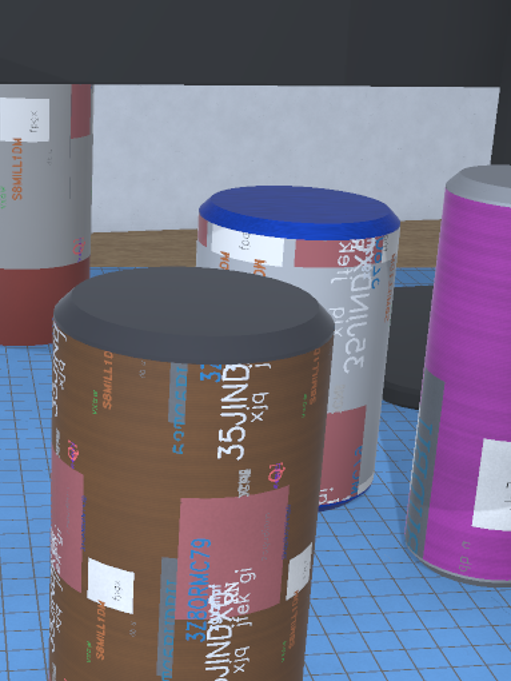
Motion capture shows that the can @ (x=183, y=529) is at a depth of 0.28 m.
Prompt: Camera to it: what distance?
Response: 0.28 m

